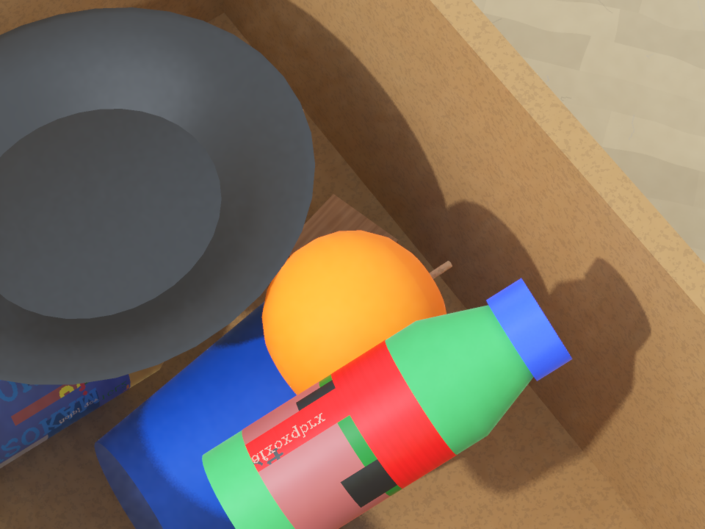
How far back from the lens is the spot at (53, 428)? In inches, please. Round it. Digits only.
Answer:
32
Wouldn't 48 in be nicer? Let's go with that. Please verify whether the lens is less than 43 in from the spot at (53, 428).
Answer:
yep
